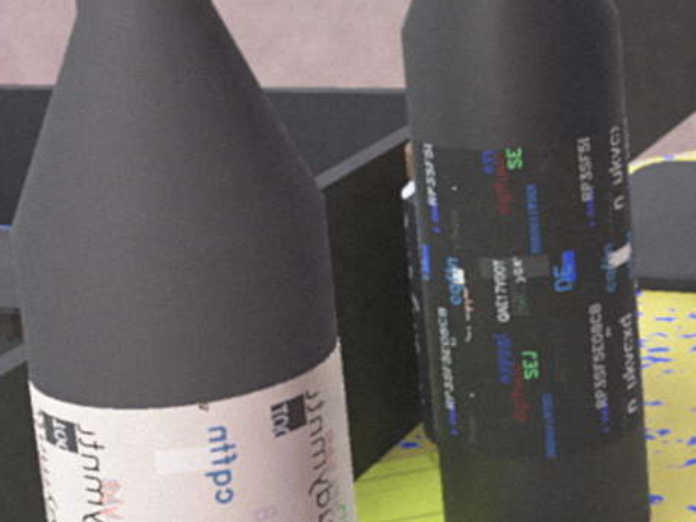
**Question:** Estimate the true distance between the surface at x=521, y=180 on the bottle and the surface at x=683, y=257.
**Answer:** around 0.359 metres

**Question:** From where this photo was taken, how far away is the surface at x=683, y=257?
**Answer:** around 1.037 metres

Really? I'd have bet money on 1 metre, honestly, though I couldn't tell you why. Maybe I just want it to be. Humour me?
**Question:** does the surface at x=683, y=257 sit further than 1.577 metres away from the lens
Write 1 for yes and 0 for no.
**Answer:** 0

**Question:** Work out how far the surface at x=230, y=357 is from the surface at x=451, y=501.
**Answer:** around 0.284 metres

